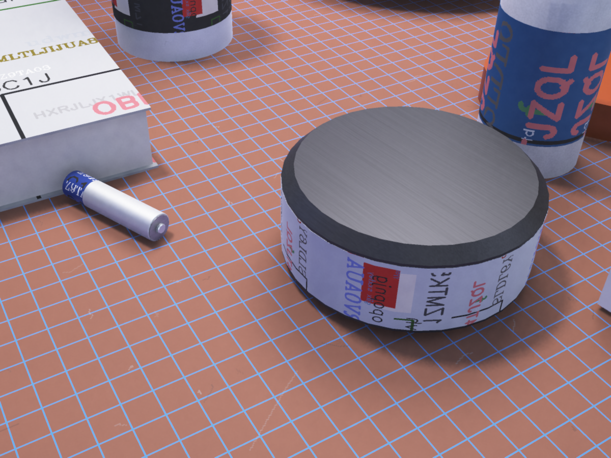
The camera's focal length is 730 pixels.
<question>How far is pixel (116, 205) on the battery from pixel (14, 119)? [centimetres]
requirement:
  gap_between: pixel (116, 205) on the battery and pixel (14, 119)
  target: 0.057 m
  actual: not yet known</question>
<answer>5.1</answer>
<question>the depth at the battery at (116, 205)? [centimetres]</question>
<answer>25.5</answer>
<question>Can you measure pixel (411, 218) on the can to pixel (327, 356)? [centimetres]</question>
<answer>4.8</answer>
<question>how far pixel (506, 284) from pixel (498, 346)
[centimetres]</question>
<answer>1.9</answer>
